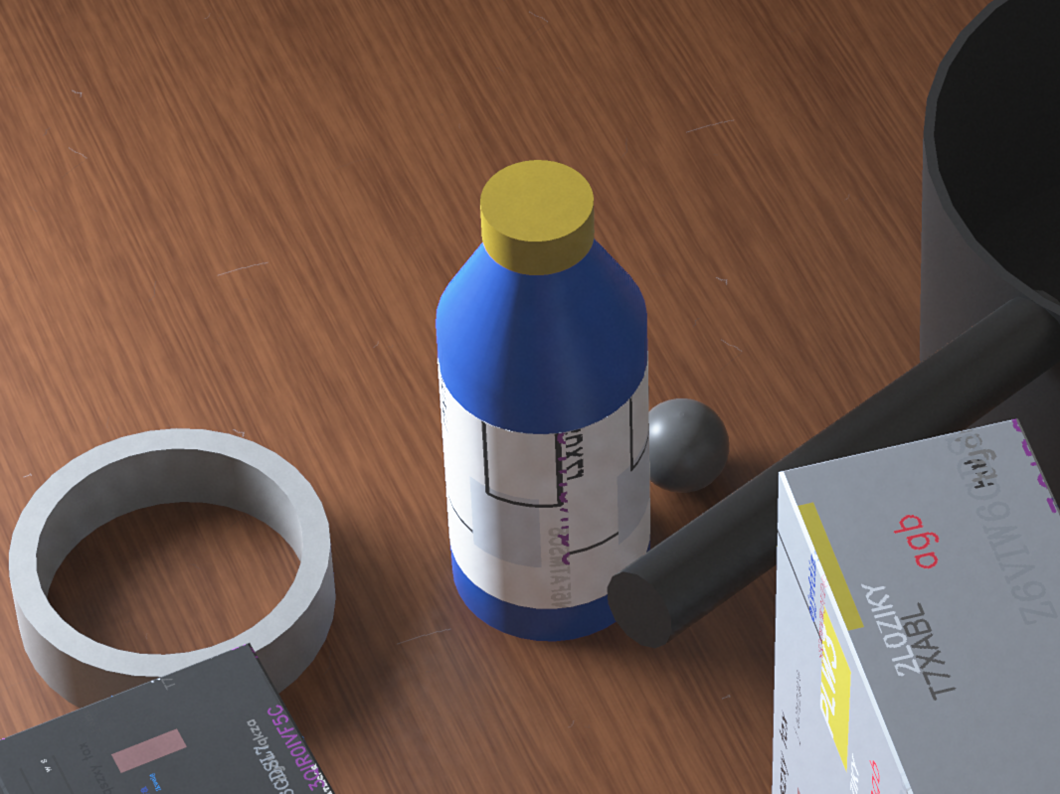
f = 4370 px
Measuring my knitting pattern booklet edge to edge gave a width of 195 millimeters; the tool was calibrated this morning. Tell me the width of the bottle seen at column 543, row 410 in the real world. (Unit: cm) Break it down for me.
Distance ≈ 119.8 cm
Edges: (441, 403), (647, 397)
Size in the image = √((647 − 441)² + (403 − 397)²) = 206 px
Physical size = distance × size in the image / focal length = 119.8 × 206 / 4370 = 5.6 cm
